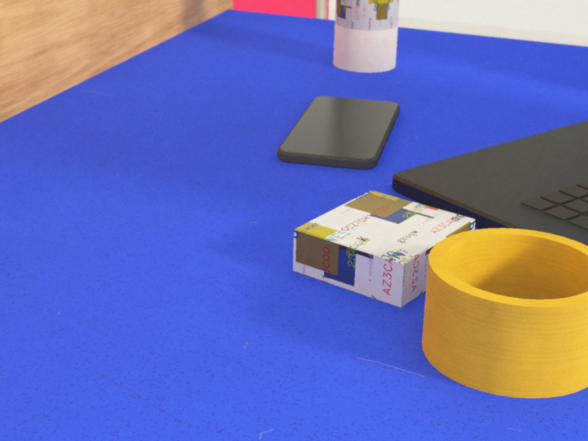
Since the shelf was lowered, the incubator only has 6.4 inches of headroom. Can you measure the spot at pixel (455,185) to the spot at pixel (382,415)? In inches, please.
~10.8 inches
